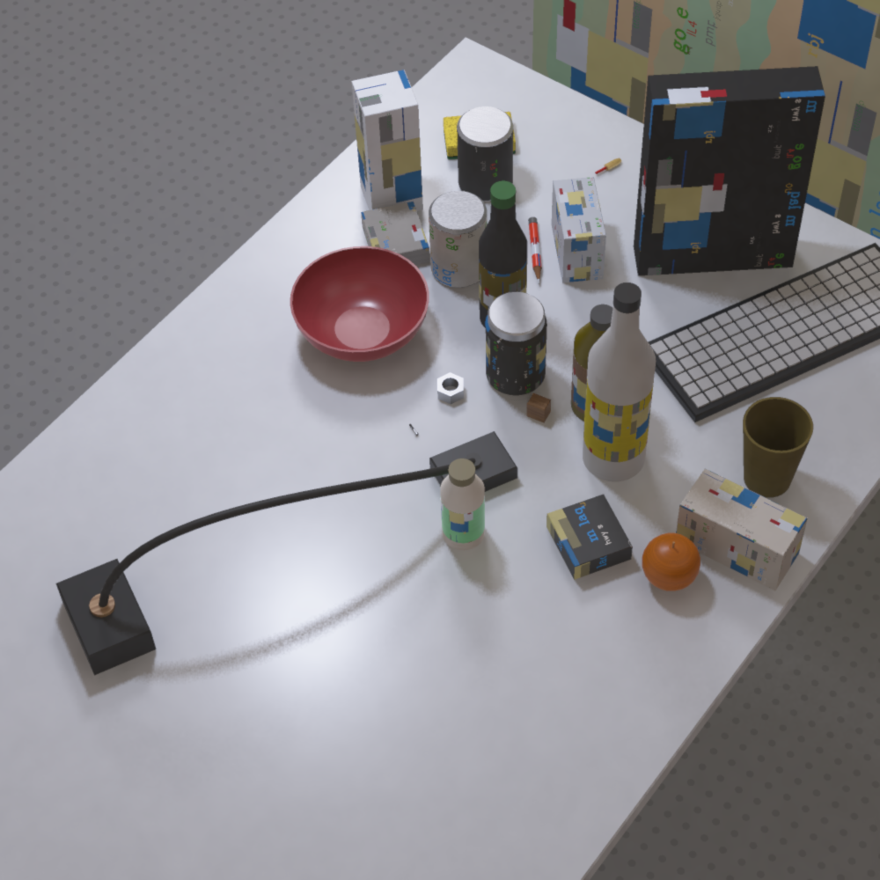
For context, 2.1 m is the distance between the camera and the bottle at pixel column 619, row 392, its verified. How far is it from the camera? 2.1 m
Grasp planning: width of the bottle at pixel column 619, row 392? roughly 0.07 m
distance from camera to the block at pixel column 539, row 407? roughly 2.27 m
